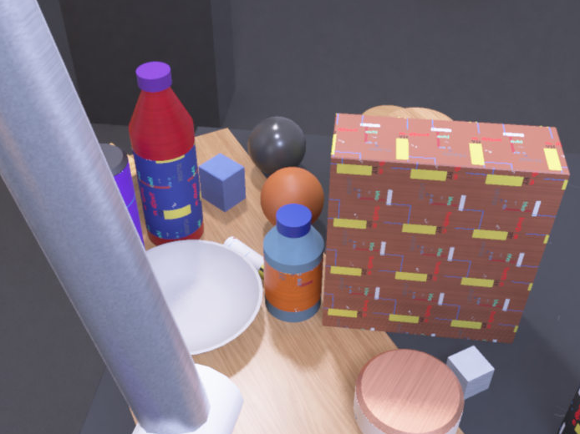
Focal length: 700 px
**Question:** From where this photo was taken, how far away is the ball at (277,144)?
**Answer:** Around 0.766 metres.

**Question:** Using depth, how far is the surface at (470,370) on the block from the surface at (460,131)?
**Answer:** Around 0.197 metres.

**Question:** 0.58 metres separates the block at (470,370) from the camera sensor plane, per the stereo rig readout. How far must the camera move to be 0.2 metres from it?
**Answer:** 0.38 metres.

